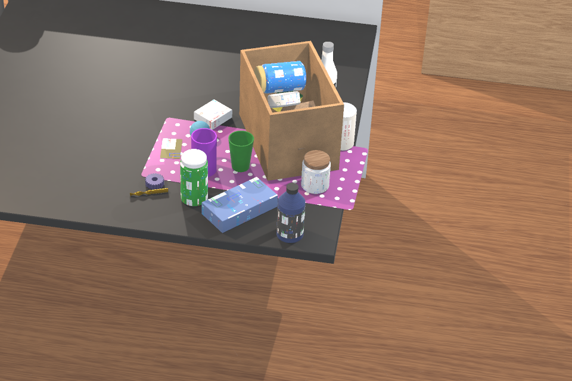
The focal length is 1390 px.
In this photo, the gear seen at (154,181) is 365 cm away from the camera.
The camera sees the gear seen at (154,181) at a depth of 365 cm.
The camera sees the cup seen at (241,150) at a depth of 366 cm.
